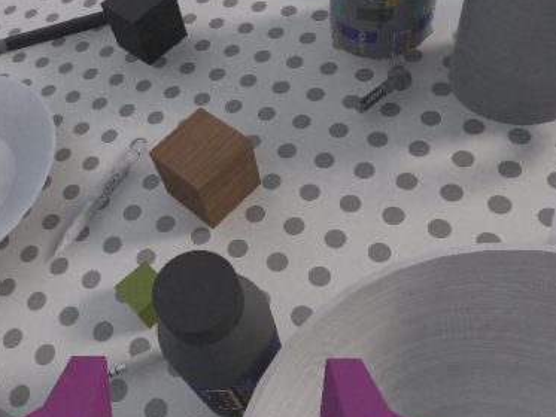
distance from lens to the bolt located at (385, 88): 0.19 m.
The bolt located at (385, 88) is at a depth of 0.19 m.
